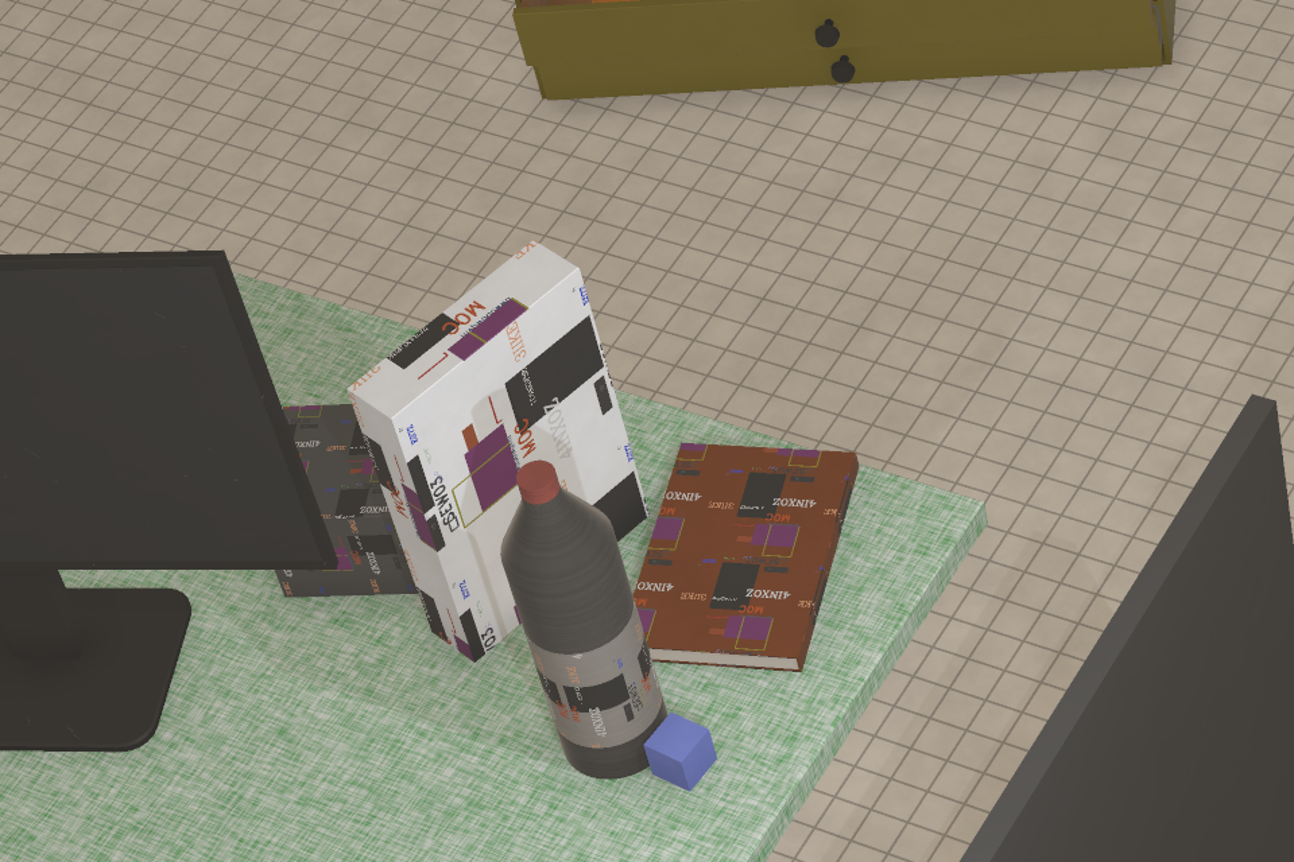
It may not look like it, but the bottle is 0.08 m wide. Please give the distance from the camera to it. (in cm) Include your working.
Physical size ≈ 8.0 cm (given)
Endpoints: (526, 635), (634, 601)
Apparent size = √((634 − 526)² + (635 − 601)²) = 113 px
Focal length ≈ 4270 px
Depth = focal length × physical size / apparent size = 4270 × 8.0 / 113 = 302.3 cm
